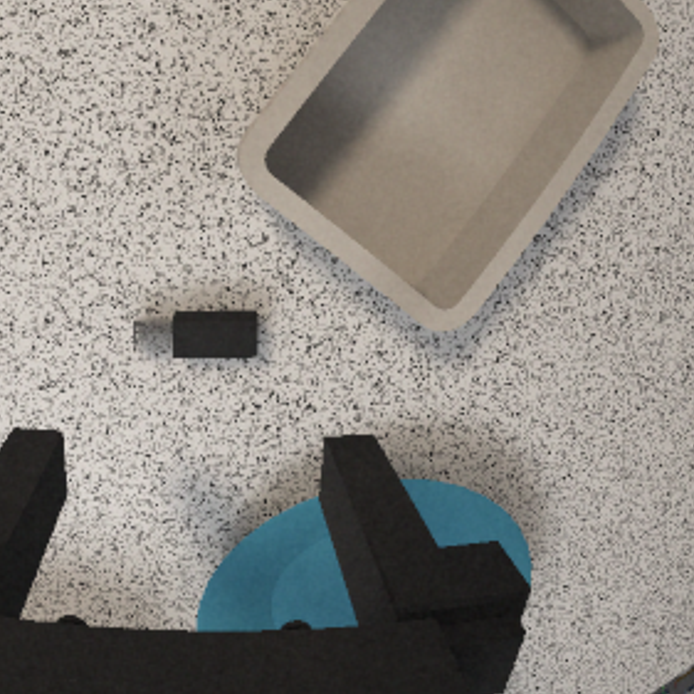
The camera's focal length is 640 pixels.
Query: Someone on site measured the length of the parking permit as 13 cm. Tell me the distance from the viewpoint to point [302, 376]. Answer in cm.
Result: 26
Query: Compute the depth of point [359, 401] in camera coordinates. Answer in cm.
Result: 26.8
